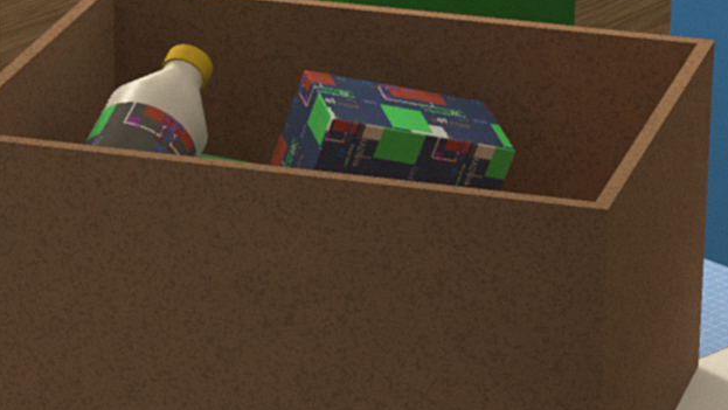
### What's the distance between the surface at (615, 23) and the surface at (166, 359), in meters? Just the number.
3.7

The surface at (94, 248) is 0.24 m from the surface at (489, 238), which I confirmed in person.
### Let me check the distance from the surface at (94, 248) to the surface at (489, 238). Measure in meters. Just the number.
0.24

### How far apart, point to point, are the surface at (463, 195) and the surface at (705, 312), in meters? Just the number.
0.46

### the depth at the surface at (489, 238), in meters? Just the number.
2.21

